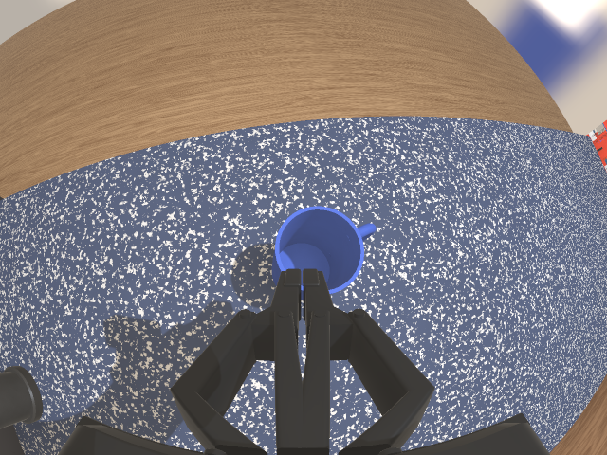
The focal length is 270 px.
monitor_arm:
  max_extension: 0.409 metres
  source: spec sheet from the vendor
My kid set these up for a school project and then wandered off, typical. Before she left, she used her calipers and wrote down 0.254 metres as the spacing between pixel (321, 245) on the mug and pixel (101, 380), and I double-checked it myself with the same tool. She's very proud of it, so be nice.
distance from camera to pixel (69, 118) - 0.989 metres
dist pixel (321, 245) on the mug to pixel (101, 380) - 0.254 metres
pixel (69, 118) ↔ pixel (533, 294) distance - 1.895 metres
